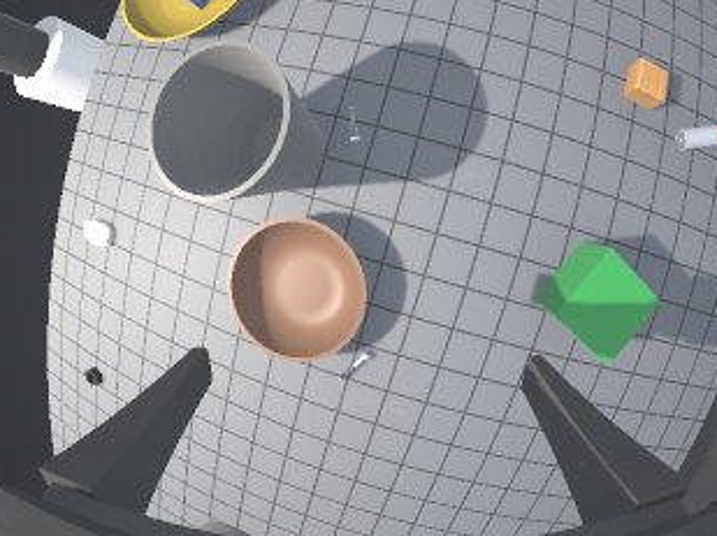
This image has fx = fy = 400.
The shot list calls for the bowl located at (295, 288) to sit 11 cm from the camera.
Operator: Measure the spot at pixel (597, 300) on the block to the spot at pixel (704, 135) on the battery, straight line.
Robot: 15.3 cm
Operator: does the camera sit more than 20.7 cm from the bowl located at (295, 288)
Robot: Yes
